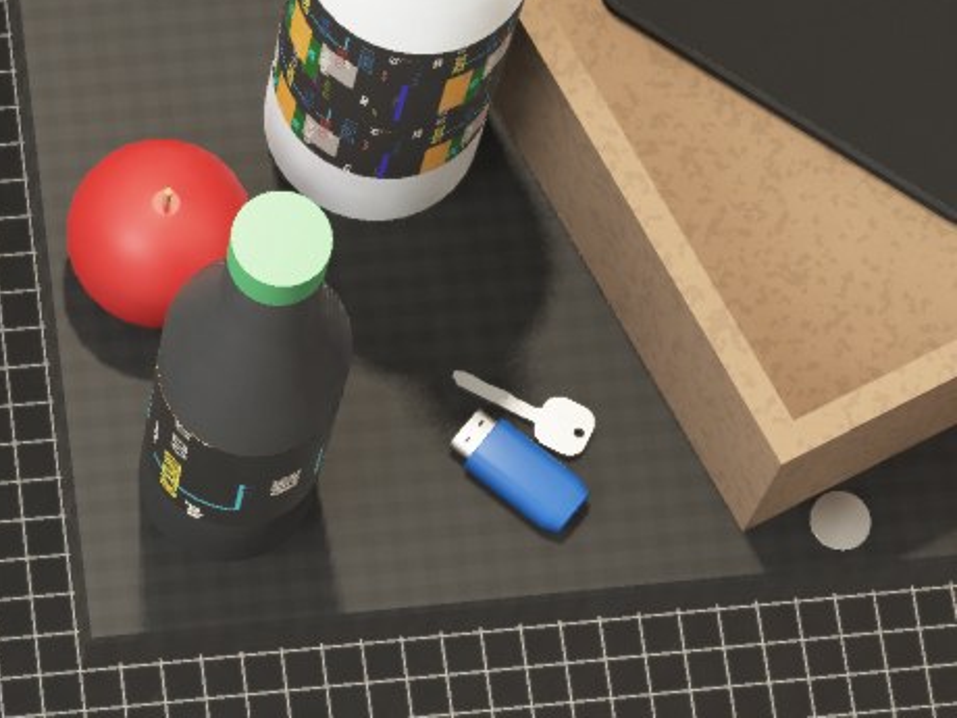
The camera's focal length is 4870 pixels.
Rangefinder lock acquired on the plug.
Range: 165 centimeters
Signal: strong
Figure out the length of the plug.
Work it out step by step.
Depth = 165.0 cm (from the question)
Edges: (465, 427), (574, 513)
Size in pixels = sqrt((574 - 465)^2 + (513 - 427)^2) = 139 px
True size = depth * size in pixels / focal length = 165.0 * 139 / 4870 = 4.7 cm
